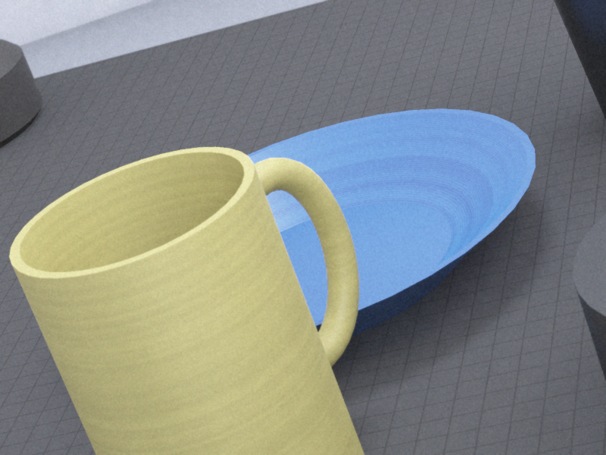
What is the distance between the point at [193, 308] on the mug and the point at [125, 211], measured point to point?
Approx. 7 cm
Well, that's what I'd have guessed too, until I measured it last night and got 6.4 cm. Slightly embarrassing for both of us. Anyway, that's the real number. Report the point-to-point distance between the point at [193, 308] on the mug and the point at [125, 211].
6.4 cm
